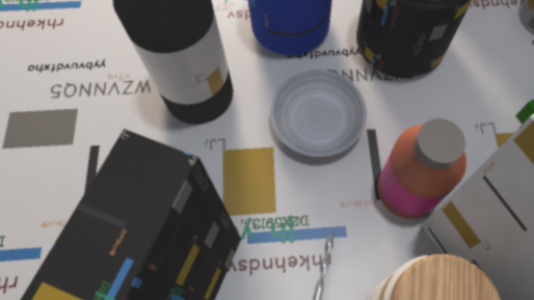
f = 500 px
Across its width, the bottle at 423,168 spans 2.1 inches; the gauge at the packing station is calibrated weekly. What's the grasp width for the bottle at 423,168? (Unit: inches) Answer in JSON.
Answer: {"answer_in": 2.1}
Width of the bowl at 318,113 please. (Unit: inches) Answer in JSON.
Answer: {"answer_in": 3.5}
